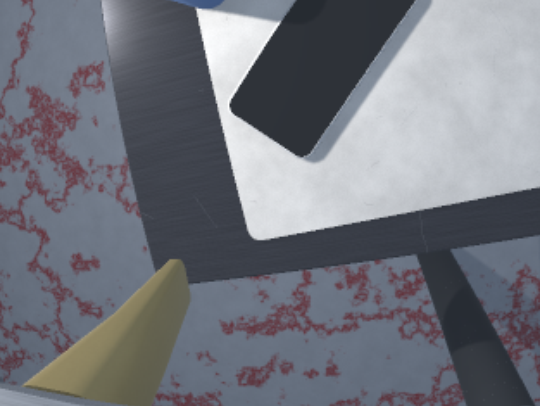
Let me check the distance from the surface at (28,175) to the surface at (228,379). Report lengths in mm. approximately 985 mm
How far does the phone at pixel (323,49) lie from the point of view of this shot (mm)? approximately 334 mm
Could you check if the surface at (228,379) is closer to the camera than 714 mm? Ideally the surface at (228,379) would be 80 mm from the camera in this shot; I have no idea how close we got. no
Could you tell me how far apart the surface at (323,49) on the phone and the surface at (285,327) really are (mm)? approximately 1218 mm
